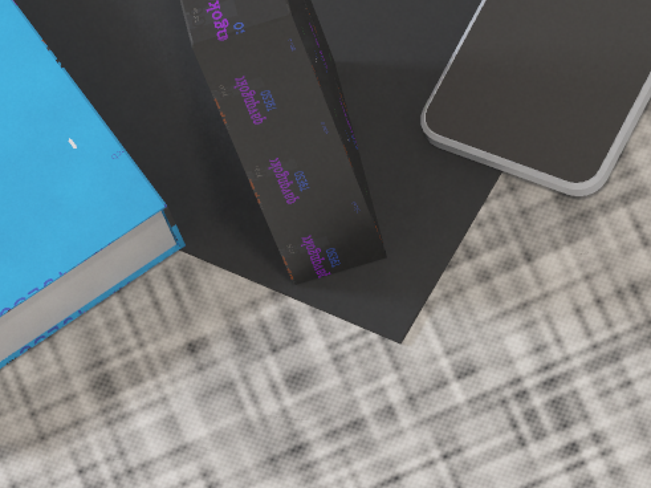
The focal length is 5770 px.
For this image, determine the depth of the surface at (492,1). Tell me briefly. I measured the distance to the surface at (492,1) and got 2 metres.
The distance from the camera to the surface at (492,1) is 2 metres.
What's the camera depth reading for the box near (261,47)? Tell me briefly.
The box near (261,47) has a depth from the camera of 1.84 metres.
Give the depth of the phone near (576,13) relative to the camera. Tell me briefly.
The depth of the phone near (576,13) is 1.99 metres.
